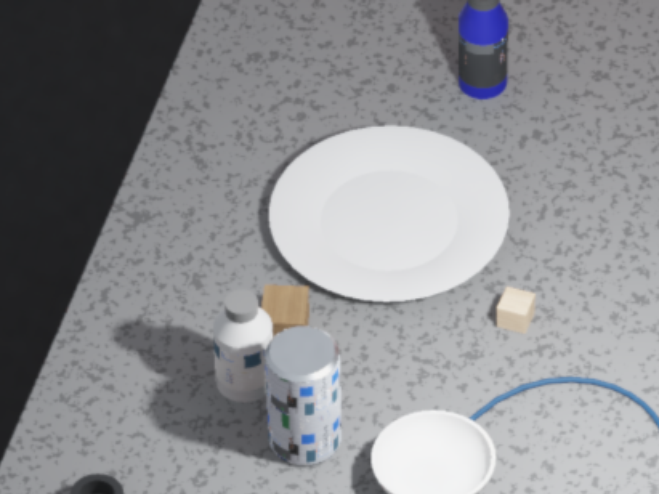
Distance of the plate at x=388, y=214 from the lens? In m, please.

~4.83 meters

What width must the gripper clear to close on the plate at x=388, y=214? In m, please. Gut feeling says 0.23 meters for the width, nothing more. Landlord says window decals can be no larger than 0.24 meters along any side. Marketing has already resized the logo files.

~0.22 meters

